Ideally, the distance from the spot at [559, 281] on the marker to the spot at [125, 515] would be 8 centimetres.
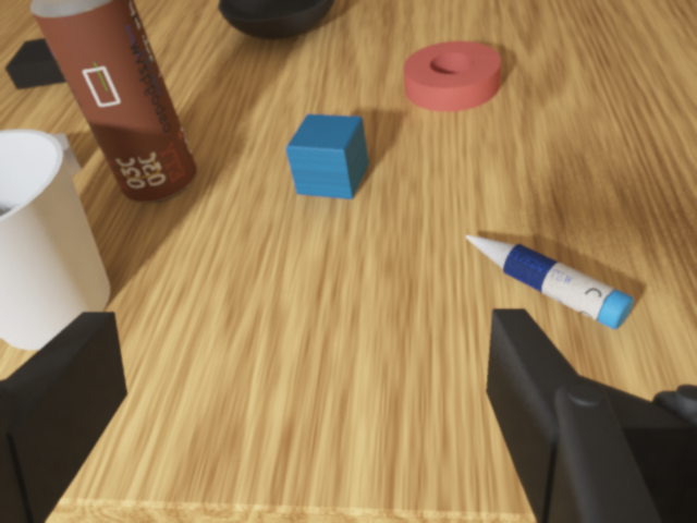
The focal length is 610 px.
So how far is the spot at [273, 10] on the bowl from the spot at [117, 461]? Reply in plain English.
Straight-line distance, the spot at [273, 10] on the bowl to the spot at [117, 461]: 47 centimetres.

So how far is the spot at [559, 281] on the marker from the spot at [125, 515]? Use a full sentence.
Going straight from the spot at [559, 281] on the marker to the spot at [125, 515] covers 22 centimetres.

